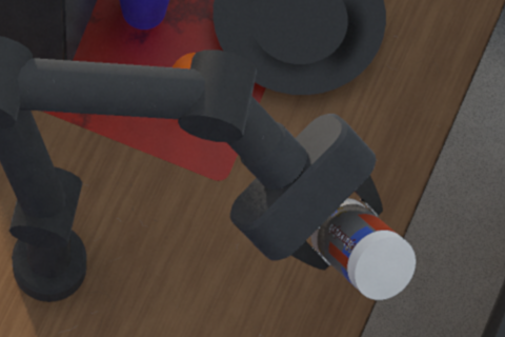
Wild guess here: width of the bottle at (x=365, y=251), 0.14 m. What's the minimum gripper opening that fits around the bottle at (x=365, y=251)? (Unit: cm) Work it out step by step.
Distance from the camera ≈ 244.0 cm
Endpoints: (344, 276), (388, 227)
Span in the image = √((388 − 344)² + (276 − 227)²) = 66 px
Focal length ≈ 2590 px
True span = distance from the camera × span in the image / focal length = 244.0 × 66 / 2590 = 6.2 cm
